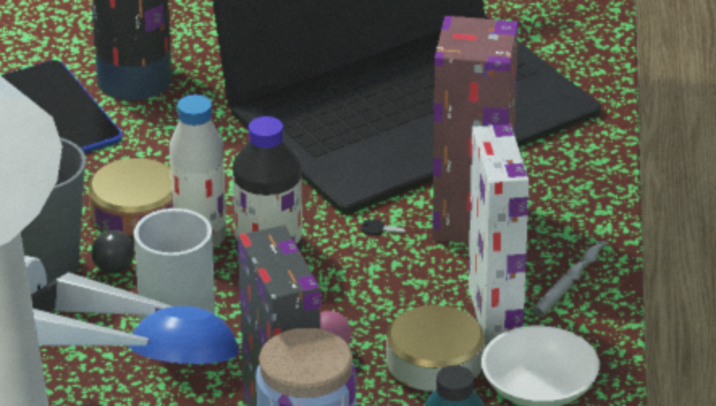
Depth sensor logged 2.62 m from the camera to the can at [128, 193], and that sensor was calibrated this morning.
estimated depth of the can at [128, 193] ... 2.62 m
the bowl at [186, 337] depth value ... 2.29 m
